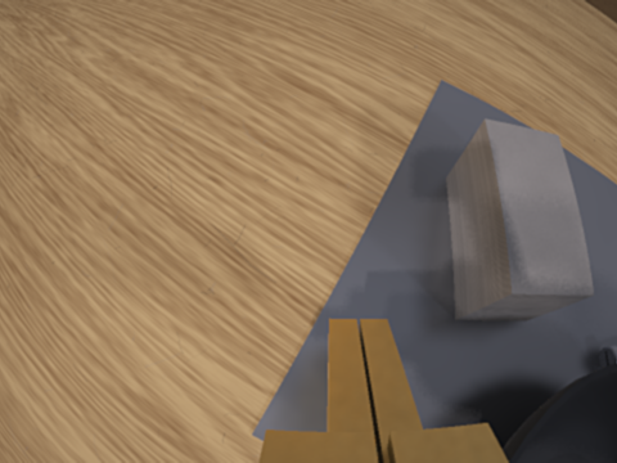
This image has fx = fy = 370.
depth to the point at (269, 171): 199 mm
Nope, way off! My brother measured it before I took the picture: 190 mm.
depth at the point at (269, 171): 190 mm
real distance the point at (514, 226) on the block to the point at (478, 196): 28 mm
